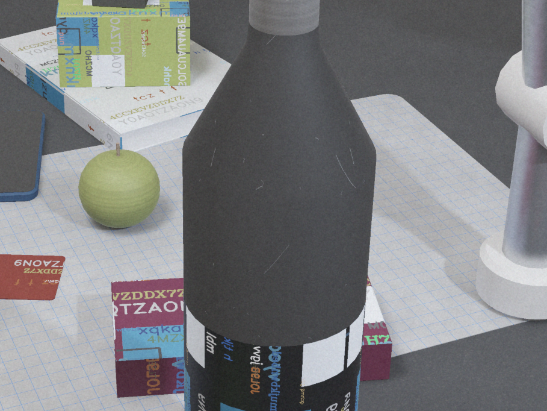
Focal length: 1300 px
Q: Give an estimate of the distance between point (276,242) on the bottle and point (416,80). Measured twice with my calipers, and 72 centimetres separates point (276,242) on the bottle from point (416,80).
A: 72 centimetres
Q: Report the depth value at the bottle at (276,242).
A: around 61.1 centimetres
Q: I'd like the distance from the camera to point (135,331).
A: around 87.7 centimetres
